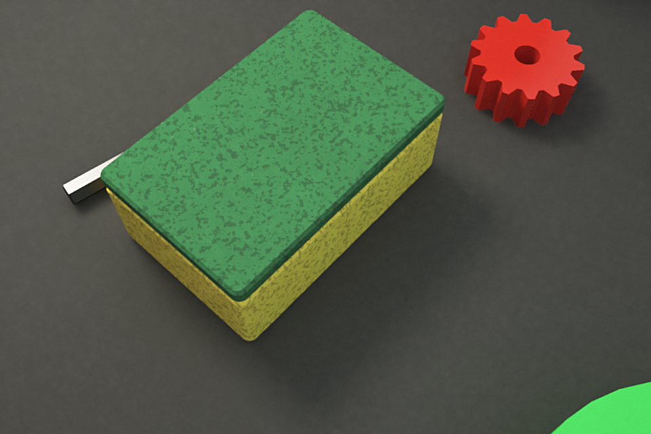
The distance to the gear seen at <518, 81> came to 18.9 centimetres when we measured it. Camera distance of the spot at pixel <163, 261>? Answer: 17 centimetres
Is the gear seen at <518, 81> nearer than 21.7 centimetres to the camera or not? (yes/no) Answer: yes
